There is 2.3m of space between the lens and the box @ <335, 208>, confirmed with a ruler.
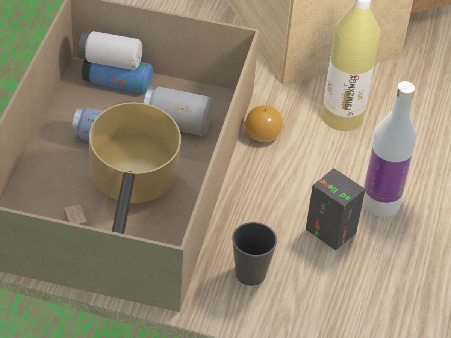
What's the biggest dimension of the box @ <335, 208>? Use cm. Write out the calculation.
Distance ≈ 230.0 cm, as given
Edge pixels: (327, 244), (341, 173)
Span in the image = √((341 - 327)² + (244 - 173)²) = 72 px
Focal length ≈ 1220 px
True span = distance × span in the image / focal length = 230.0 × 72 / 1220 = 13.6 cm
